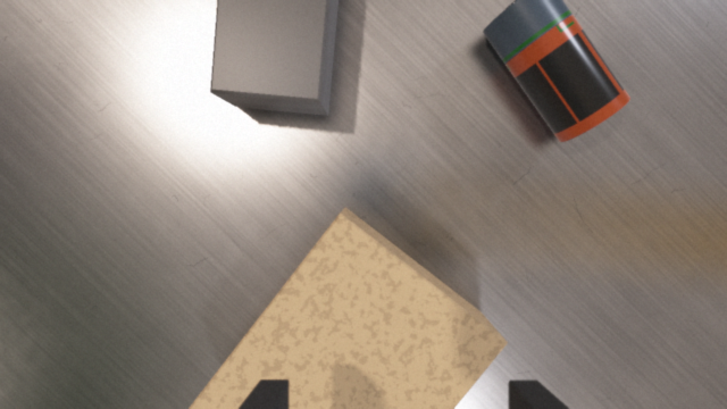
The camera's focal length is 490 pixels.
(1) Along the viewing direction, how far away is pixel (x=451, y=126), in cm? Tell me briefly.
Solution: Close to 23 centimetres.
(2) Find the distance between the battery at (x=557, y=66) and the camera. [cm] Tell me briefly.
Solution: Approximately 20 centimetres.
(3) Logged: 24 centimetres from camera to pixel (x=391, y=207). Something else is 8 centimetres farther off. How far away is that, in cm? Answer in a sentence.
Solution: That comes to 32 centimetres.
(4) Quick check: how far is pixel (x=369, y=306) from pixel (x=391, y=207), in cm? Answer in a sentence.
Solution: I get 6 centimetres.
